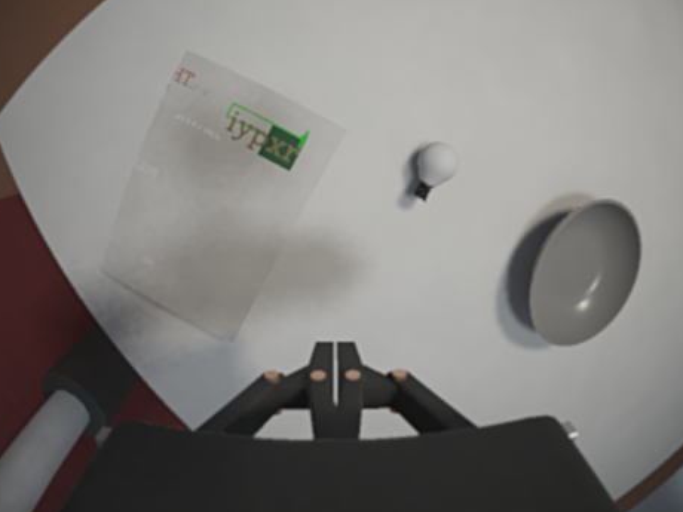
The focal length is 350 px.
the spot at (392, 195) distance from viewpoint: 9 in
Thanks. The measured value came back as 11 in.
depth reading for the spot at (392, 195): 11 in
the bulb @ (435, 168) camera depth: 10 in
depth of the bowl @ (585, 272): 12 in
